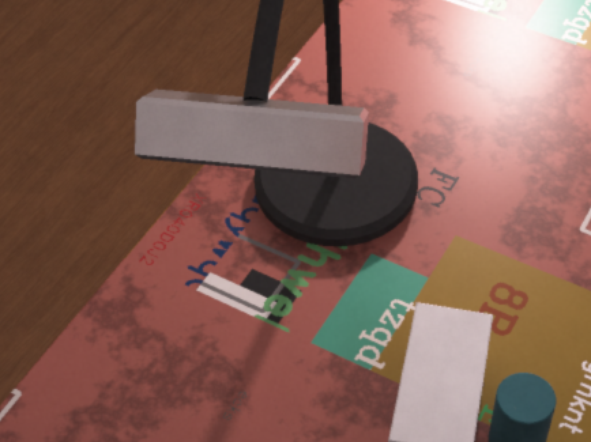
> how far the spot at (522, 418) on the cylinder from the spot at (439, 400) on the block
0.049 meters
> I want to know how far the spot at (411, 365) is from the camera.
0.715 meters
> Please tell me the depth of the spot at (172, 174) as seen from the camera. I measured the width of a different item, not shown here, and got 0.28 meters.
2.132 meters
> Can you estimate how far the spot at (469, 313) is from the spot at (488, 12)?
0.353 meters
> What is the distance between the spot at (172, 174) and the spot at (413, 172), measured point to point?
1.305 meters
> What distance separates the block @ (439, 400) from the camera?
0.698 meters
